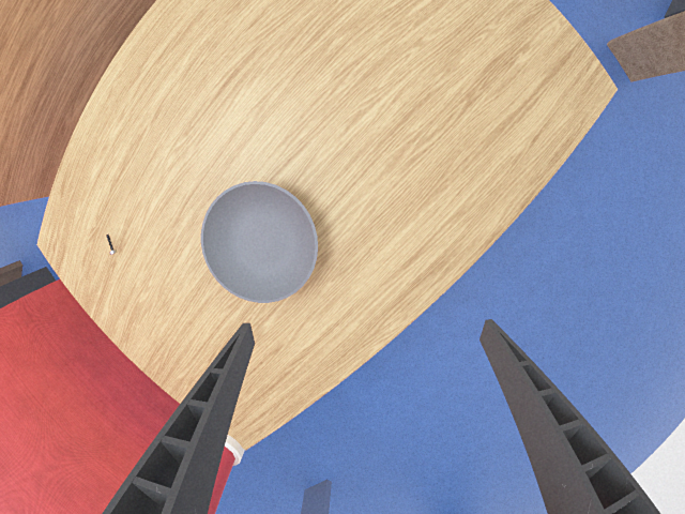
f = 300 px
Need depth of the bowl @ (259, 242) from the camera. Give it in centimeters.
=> About 33.4 cm.
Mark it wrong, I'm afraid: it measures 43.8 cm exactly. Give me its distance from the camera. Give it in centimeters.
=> 43.8 cm.
